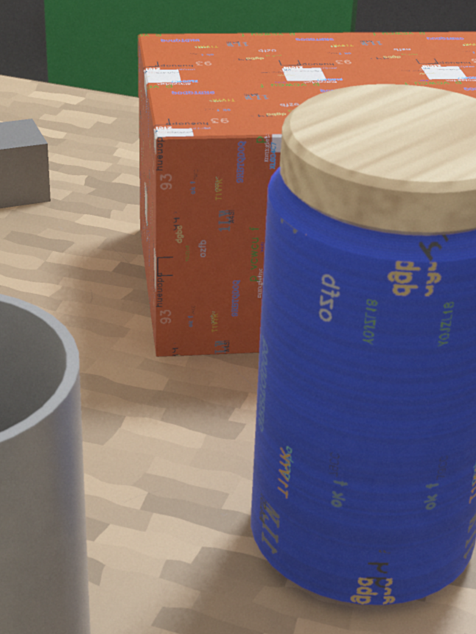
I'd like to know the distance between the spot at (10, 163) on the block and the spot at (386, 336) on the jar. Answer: Close to 311 mm.
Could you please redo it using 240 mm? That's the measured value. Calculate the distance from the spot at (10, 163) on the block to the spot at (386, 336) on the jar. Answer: It's 240 mm.
